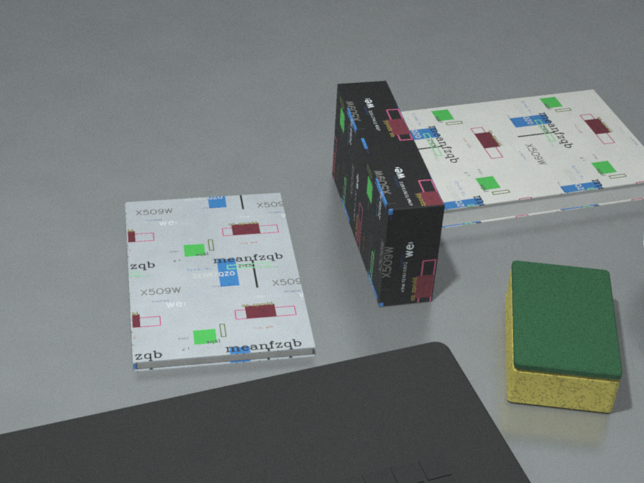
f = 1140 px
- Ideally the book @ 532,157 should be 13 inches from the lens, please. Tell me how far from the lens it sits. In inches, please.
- approx. 38.6 inches
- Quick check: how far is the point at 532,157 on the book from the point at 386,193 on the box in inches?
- approx. 8.8 inches
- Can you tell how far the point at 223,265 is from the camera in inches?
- approx. 34 inches
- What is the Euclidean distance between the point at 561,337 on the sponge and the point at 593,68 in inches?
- approx. 17.9 inches
